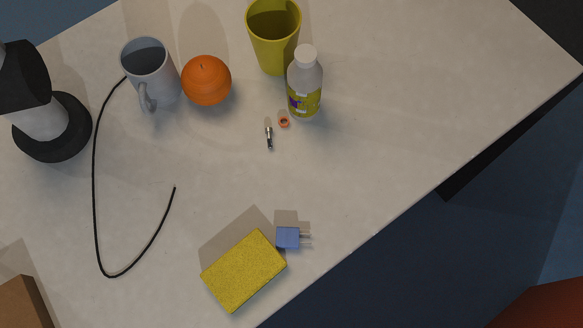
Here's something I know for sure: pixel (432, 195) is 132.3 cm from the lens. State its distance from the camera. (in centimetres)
132.3 cm

